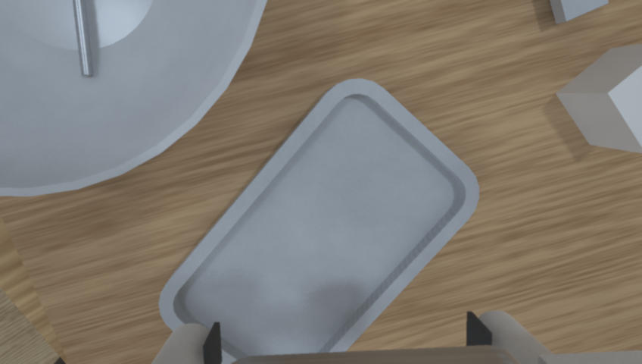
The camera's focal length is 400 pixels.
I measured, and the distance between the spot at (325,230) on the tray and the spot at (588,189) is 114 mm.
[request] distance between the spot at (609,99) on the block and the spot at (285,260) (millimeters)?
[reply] Around 131 mm
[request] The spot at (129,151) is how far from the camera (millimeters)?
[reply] Around 117 mm
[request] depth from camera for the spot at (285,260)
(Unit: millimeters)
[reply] Around 166 mm
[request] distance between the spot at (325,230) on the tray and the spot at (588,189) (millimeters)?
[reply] 114 mm
